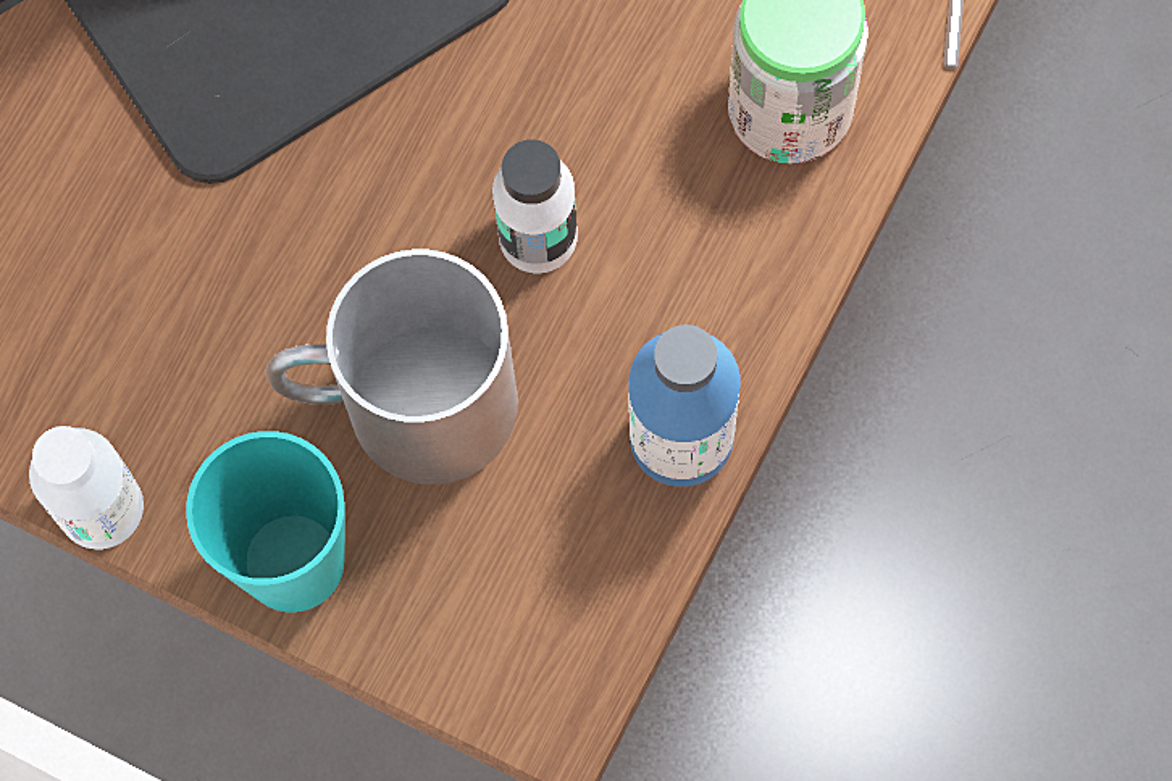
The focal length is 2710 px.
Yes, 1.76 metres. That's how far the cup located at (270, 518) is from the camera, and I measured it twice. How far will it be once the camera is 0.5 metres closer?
1.26 metres
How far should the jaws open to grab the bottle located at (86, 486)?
0.06 metres
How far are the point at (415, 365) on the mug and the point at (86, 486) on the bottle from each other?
0.24 metres
